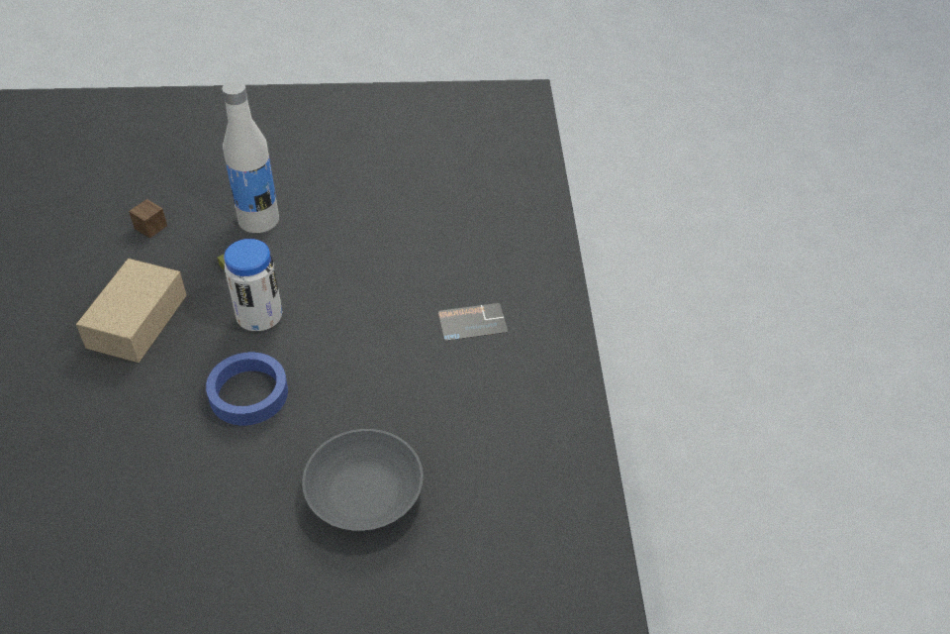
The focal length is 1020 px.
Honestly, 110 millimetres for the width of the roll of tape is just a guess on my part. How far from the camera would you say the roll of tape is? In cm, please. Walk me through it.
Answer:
True size: about 9.4 cm
Edge pixels: (209, 398), (285, 379)
Size in the image = sqrt((285 - 209)^2 + (398 - 379)^2) = 78 px
Distance from the camera = focal length * true size / size in the image = 1020 * 9.4 / 78 = 122.9 cm
